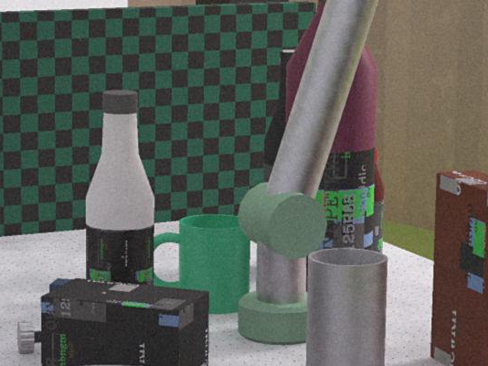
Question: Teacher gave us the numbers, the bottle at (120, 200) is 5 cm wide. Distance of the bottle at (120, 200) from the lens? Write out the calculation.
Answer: Actual span ≈ 5.0 cm (as stated)
Edges: (90, 187), (150, 187)
Span in the image = 150 − 90 = 60 px
Focal length ≈ 1940 px
Depth = focal length × actual span / span in the image = 1940 × 5.0 / 60 = 161.7 cm
